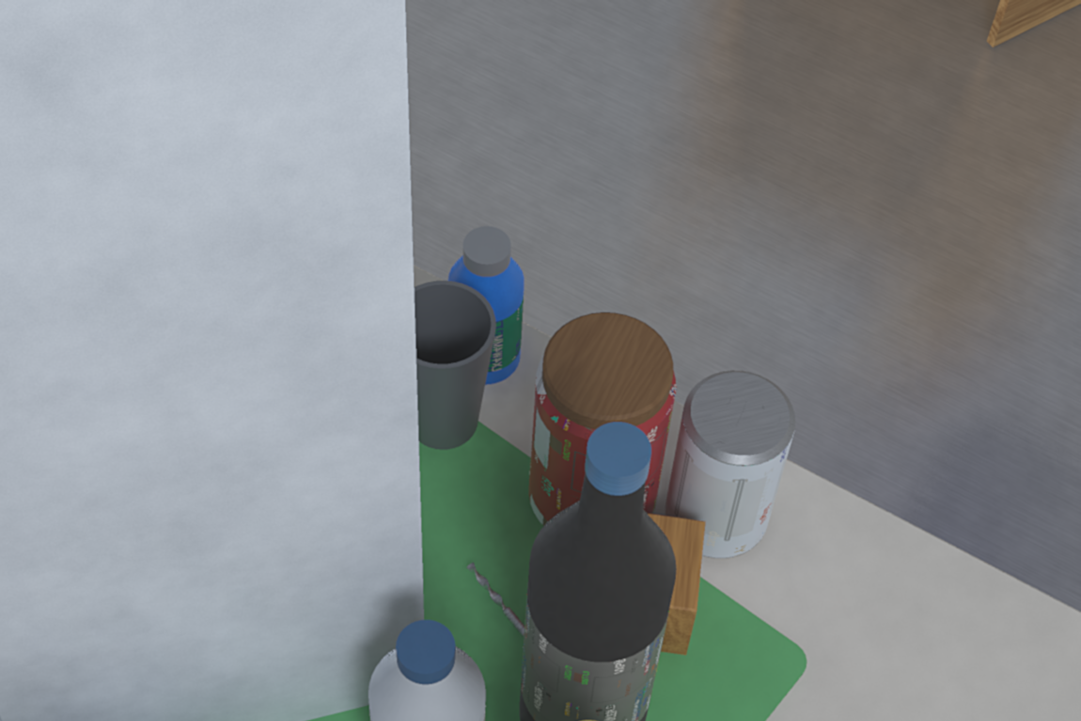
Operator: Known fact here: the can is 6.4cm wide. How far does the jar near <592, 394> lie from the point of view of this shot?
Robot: About 107.8cm.
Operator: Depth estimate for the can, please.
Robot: About 109.5cm.
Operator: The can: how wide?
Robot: 6.4cm.
